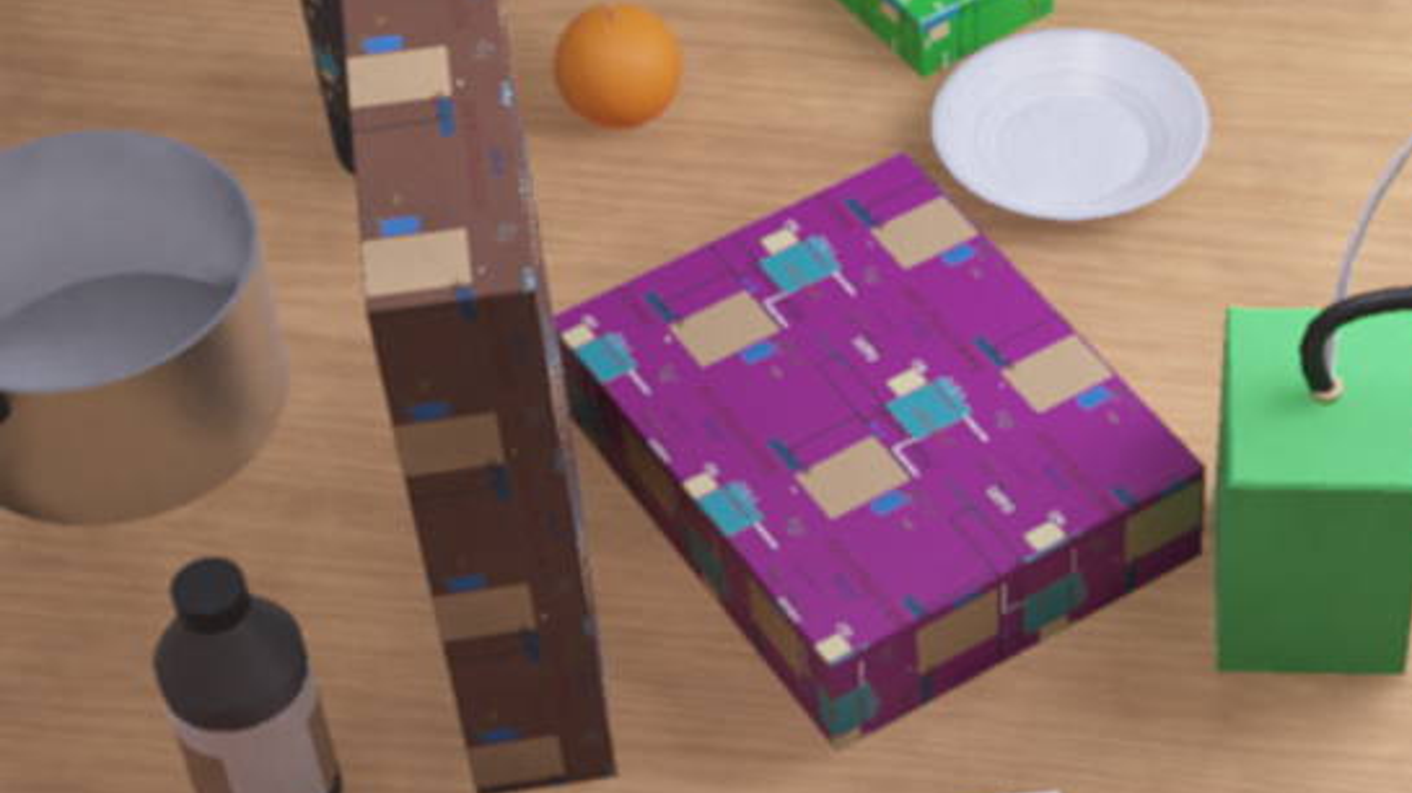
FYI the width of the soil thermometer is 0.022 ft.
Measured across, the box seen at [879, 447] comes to 0.7 ft.
